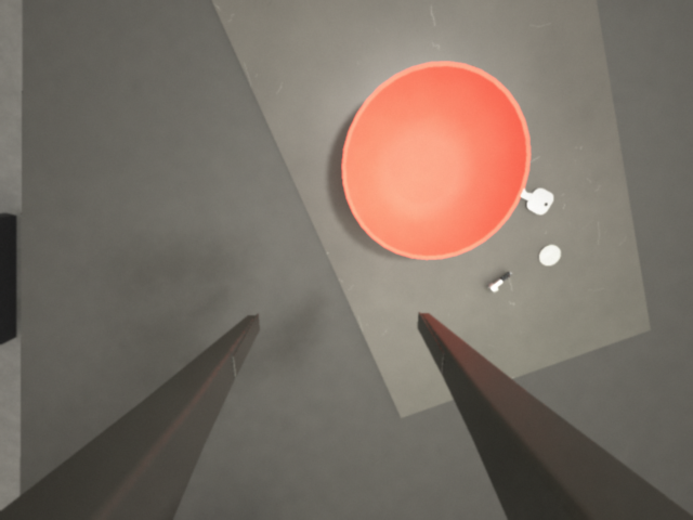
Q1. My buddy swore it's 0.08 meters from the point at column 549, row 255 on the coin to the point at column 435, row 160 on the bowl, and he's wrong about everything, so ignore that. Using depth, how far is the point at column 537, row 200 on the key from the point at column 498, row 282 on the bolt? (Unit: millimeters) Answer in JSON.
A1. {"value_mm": 89}

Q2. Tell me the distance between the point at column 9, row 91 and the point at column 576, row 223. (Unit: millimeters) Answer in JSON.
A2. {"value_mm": 1767}

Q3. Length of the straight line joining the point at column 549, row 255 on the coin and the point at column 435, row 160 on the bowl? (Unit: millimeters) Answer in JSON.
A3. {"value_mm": 158}

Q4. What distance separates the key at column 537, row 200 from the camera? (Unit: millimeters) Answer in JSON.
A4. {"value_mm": 294}

